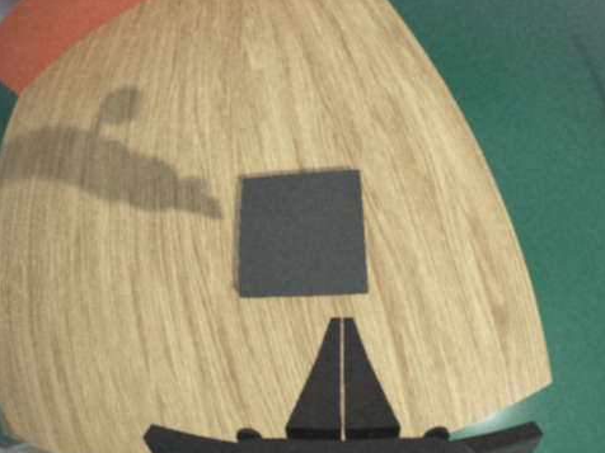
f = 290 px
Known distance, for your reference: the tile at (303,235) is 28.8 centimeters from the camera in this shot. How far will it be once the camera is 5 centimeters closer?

23.8 centimeters

